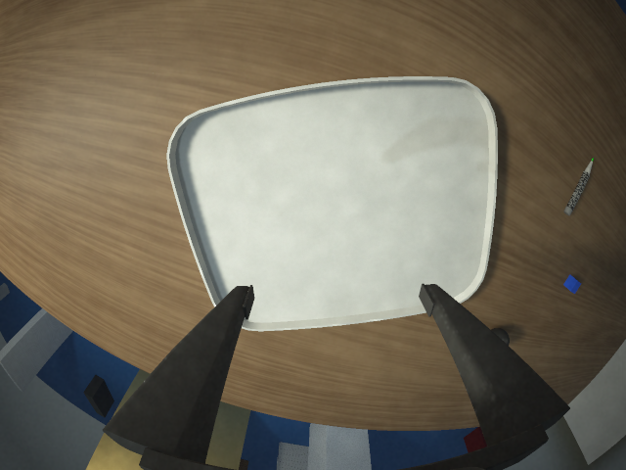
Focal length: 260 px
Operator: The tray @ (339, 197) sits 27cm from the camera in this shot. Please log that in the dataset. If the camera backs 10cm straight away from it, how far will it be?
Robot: 37cm
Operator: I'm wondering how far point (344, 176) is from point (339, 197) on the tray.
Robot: Around 2.2cm
